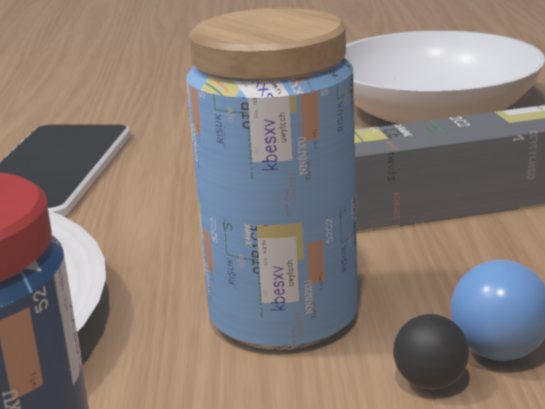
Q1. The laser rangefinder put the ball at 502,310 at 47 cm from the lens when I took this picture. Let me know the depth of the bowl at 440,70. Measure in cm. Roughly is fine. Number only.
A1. 91

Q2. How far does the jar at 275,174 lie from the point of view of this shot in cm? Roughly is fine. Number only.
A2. 47

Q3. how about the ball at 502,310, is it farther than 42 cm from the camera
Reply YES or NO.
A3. YES

